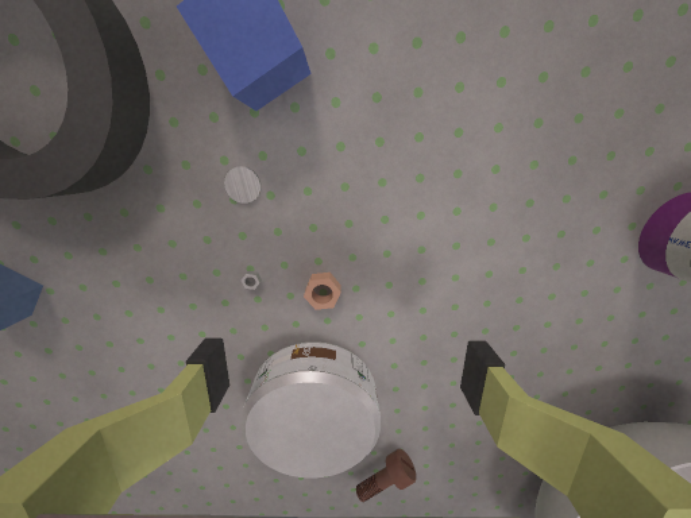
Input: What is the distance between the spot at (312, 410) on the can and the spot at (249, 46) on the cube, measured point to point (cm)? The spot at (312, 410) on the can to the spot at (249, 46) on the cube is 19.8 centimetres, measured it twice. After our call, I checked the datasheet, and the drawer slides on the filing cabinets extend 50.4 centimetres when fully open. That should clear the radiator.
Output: 19.8 centimetres
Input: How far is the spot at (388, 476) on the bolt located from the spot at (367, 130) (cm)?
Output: 26.9 centimetres
